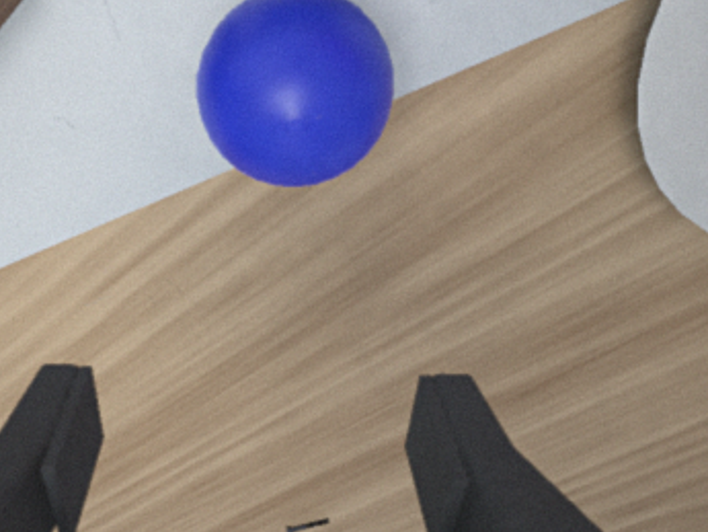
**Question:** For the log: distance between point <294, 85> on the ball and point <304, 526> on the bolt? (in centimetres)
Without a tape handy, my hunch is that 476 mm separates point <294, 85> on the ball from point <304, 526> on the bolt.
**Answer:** approx 26.7 cm

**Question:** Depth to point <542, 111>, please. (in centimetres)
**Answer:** That's 20.6 cm.

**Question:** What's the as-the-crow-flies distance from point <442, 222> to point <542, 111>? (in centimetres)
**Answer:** Around 5.2 cm.

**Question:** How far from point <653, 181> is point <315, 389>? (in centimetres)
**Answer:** 15.9 cm or so.

